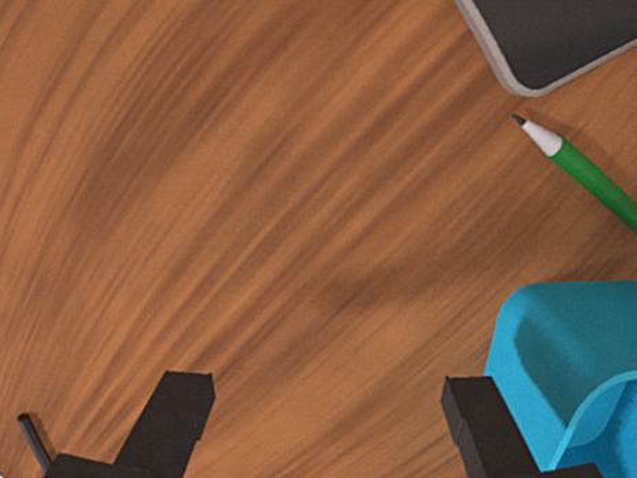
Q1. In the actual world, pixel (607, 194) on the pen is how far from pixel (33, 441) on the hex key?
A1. ~0.258 metres

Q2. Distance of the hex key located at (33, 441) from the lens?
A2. Its depth is about 0.146 metres.

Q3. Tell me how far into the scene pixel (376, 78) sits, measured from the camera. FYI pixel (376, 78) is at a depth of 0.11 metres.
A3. It's 0.11 metres.

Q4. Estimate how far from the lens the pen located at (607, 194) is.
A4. Depth: 0.112 metres.

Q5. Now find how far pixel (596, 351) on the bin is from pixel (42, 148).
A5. Straight line: 0.181 metres.

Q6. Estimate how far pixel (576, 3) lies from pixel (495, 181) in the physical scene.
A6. Straight line: 0.065 metres.

